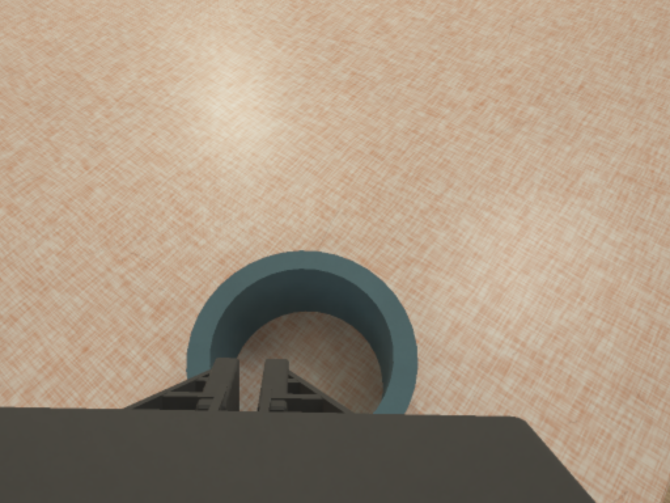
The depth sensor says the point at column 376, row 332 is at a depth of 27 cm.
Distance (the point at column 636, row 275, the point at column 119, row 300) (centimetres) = 34
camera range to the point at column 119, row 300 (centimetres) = 31
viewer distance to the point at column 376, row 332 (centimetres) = 27
